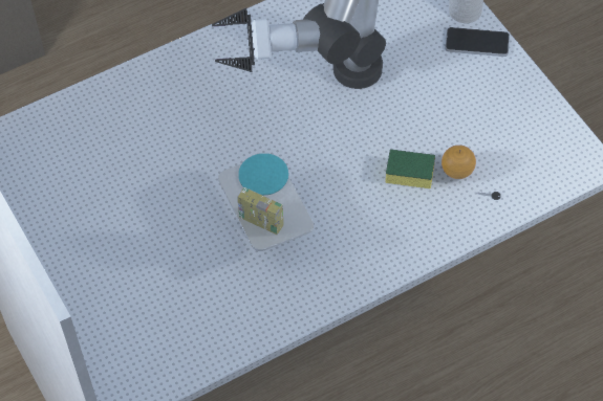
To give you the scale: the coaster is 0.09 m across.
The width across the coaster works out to 0.09 m.
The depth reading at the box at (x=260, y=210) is 2.65 m.
